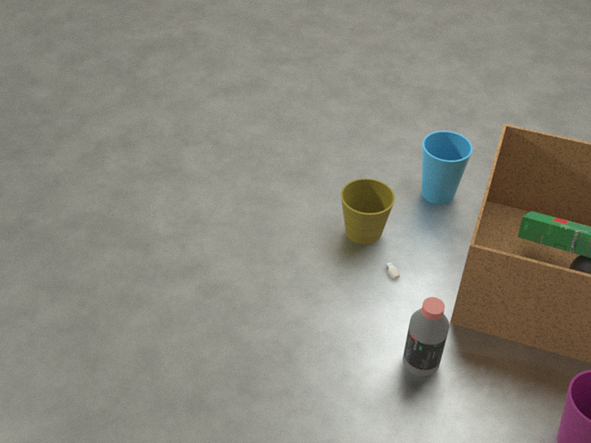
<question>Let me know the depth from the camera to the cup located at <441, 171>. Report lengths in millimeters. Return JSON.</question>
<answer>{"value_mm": 1289}</answer>
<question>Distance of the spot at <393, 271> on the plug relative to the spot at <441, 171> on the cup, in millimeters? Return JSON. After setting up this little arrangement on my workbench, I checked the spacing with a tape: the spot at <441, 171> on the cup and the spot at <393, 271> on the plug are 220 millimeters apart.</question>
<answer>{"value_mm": 220}</answer>
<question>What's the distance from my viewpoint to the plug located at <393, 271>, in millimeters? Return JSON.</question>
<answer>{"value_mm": 1339}</answer>
